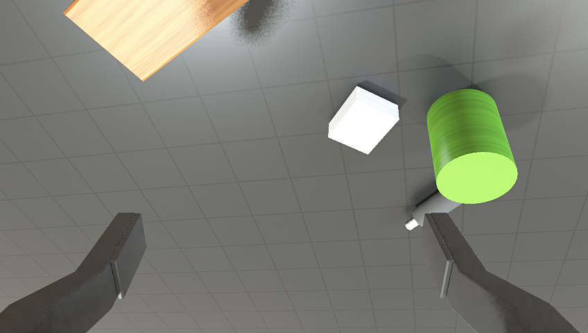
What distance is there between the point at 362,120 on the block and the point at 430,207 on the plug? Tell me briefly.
Estimated: 7.7 centimetres.
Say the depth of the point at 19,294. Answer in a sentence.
That's 41.2 centimetres.
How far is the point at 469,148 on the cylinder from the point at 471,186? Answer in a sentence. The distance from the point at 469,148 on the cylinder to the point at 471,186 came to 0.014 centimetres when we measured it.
About 2 centimetres, going by the photo. Is 0.014 centimetres a typo?
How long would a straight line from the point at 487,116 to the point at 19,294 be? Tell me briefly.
~41.3 centimetres
